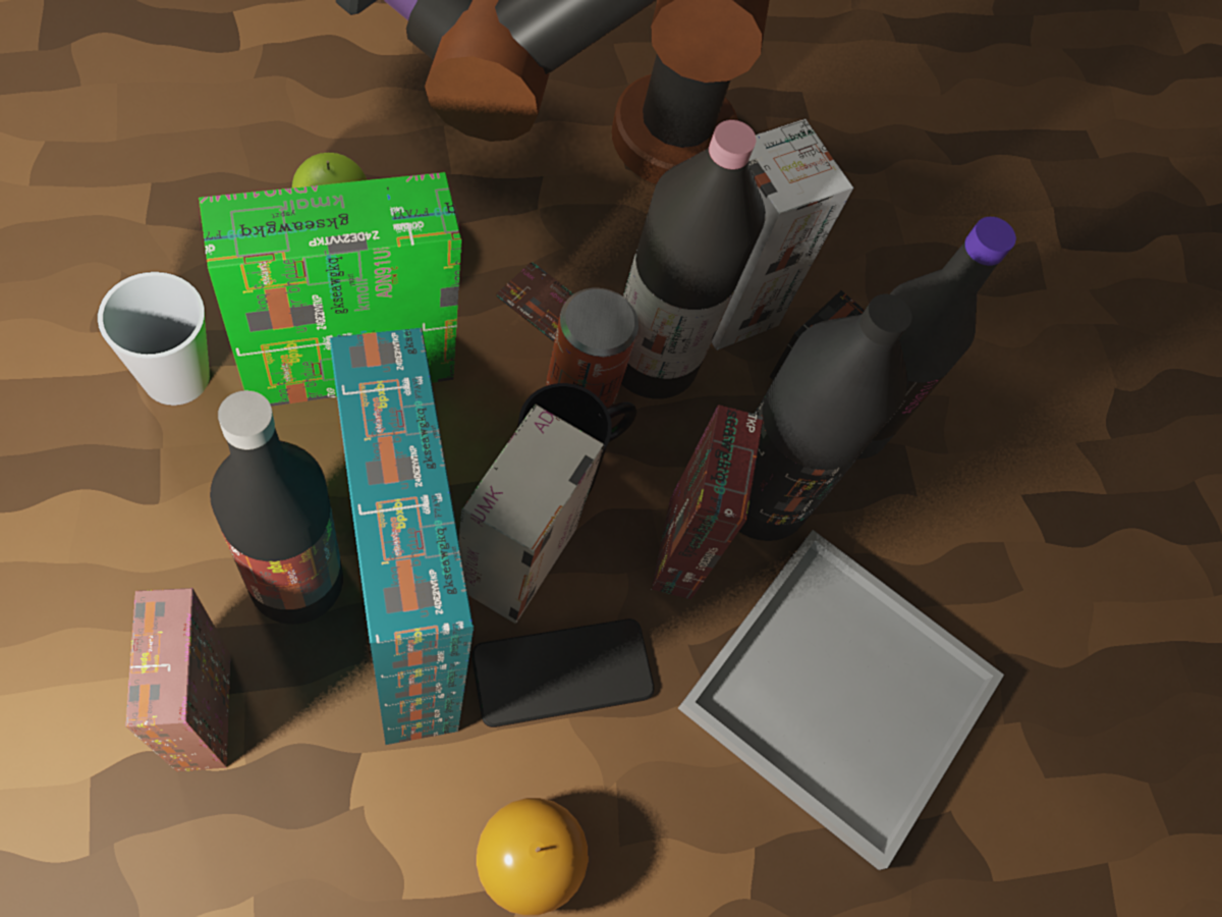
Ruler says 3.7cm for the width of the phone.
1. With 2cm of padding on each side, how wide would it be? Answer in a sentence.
Going by the figure you gave, it's 7.7cm.
